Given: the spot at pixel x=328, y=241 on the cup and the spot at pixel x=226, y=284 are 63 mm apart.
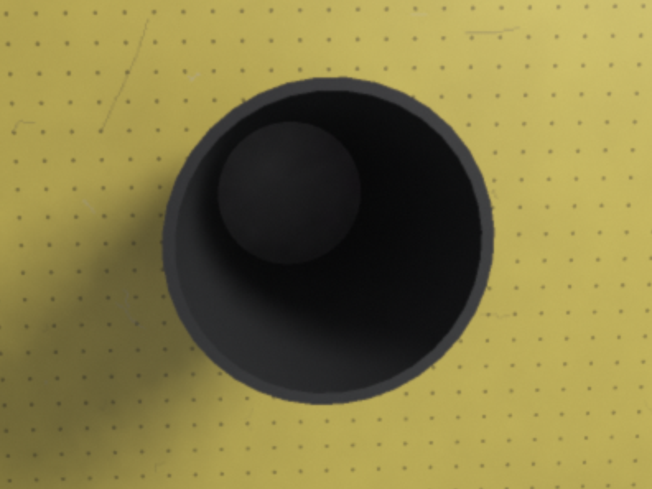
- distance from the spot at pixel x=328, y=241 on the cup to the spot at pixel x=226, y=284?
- 63 mm
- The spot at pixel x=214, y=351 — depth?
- 214 mm
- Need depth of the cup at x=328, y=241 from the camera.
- 315 mm
